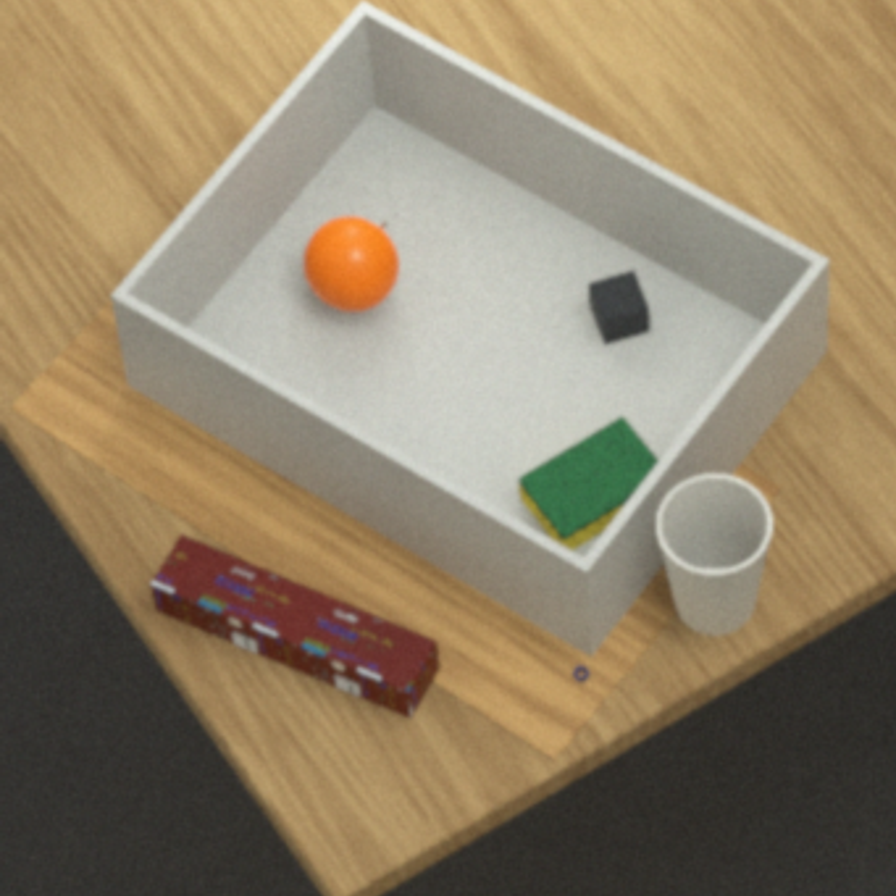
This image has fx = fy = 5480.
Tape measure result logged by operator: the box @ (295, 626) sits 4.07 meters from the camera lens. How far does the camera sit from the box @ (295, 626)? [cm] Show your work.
Depth ≈ 407.0 cm (given)
So the depth is 407.0 cm.
